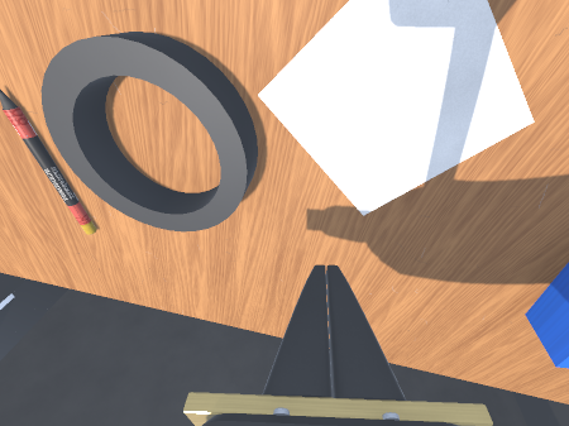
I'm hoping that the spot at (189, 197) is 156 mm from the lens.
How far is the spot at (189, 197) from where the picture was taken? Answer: 183 mm
